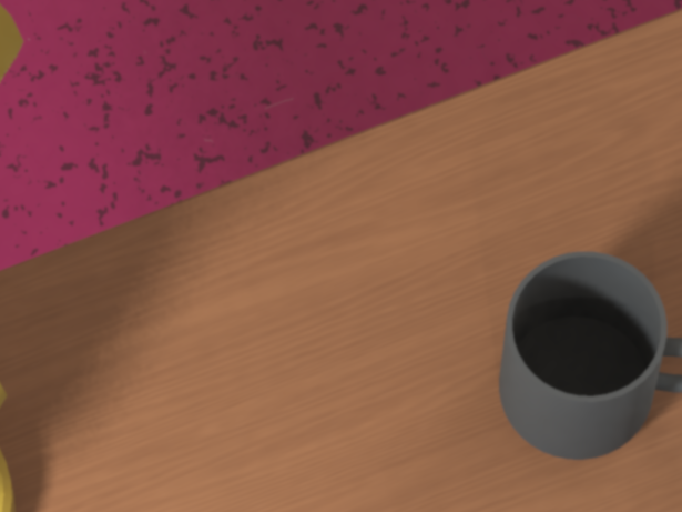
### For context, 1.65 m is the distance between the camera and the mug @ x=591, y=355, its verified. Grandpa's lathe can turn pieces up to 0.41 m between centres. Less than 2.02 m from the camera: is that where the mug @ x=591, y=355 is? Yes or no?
yes

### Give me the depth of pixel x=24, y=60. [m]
about 2.36 m

